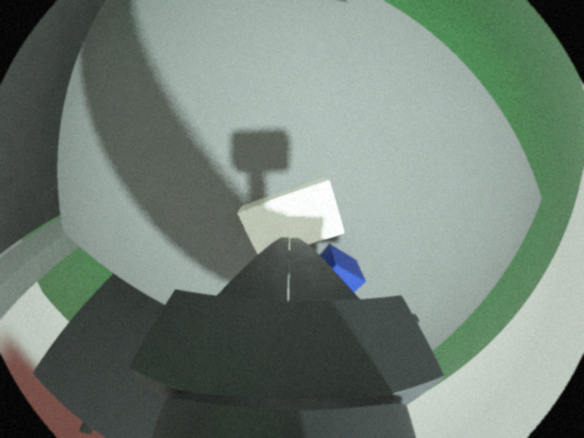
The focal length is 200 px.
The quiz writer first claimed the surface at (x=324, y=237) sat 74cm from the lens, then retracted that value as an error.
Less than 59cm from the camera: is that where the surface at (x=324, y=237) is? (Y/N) Y
